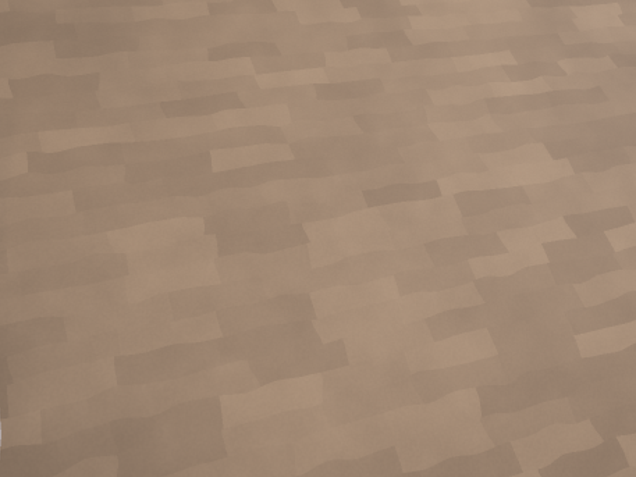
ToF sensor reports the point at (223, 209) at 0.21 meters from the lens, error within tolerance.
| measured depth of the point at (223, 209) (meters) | 0.21 |
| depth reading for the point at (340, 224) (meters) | 0.21 |
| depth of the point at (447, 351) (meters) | 0.19 |
